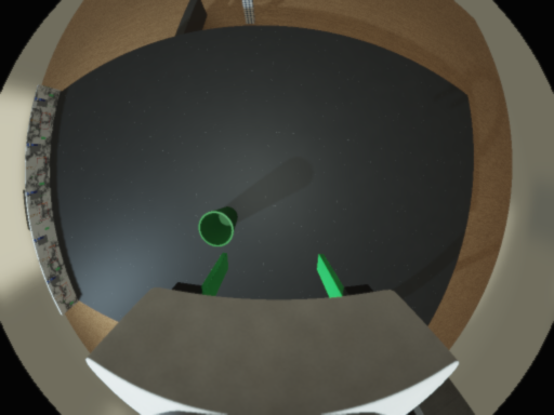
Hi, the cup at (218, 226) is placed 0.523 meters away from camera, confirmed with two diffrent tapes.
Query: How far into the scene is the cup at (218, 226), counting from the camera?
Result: 0.523 meters
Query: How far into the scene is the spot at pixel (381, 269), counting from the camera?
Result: 0.615 meters
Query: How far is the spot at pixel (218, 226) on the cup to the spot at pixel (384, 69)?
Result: 0.809 meters
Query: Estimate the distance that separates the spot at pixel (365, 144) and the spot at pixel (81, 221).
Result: 1.259 meters
